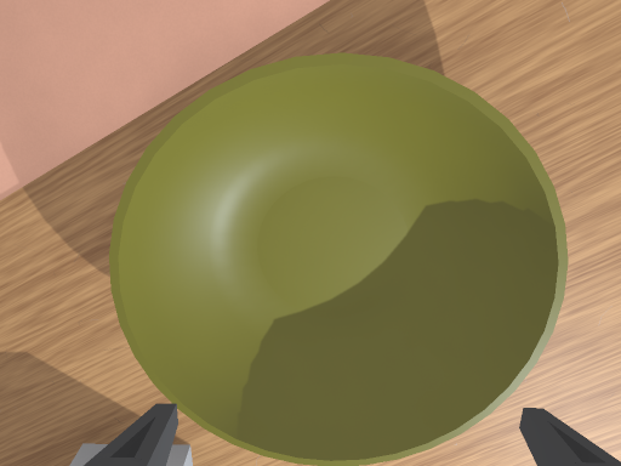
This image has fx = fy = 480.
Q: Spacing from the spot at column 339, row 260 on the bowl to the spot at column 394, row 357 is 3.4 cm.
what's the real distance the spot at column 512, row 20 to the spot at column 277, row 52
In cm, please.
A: 5.9 cm
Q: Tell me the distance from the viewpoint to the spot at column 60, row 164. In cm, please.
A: 13.5 cm
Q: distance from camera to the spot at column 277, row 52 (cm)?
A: 12.3 cm
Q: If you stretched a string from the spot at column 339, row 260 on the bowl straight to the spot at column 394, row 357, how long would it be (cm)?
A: 3.4 cm
